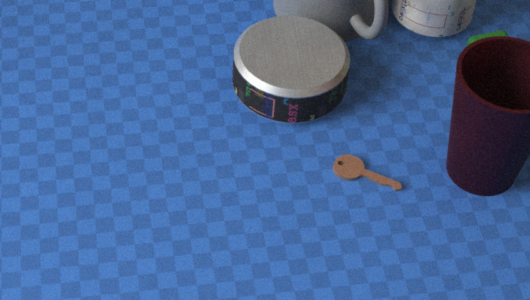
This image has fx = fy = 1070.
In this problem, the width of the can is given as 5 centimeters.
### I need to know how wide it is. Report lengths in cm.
5 centimetres

